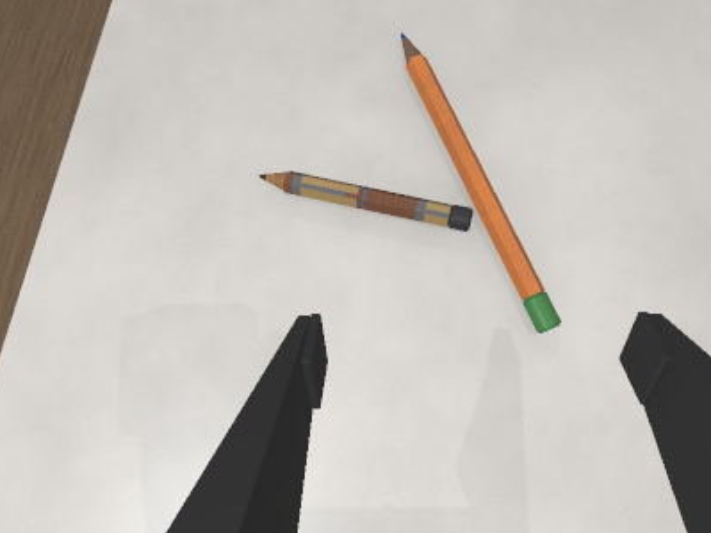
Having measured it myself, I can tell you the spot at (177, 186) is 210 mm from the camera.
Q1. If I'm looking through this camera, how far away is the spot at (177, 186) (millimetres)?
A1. 210

